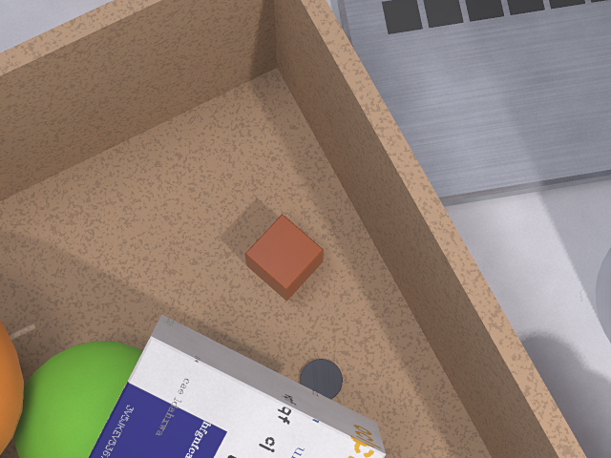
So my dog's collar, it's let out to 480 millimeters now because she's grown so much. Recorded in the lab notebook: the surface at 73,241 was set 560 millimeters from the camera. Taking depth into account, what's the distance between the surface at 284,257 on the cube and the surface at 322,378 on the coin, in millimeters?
55
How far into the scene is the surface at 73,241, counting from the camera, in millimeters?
560
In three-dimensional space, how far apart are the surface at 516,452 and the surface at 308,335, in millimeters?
109
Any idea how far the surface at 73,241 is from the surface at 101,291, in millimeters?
26
